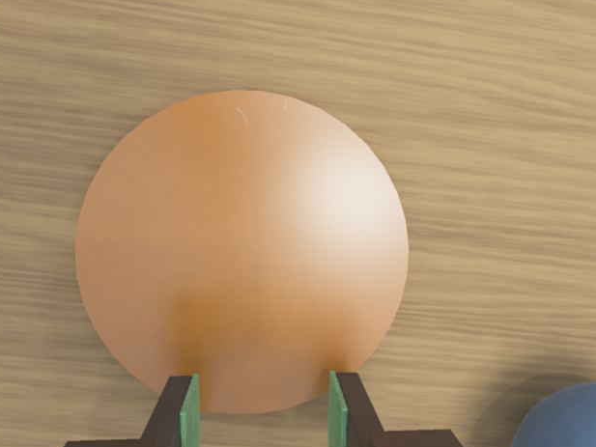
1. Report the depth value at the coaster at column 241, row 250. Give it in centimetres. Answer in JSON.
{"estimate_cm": 12.6}
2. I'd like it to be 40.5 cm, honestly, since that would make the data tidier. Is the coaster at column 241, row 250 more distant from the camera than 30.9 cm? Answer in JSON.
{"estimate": false}
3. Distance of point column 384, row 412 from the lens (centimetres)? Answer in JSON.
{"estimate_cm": 14.1}
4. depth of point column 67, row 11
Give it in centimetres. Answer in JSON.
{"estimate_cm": 11.7}
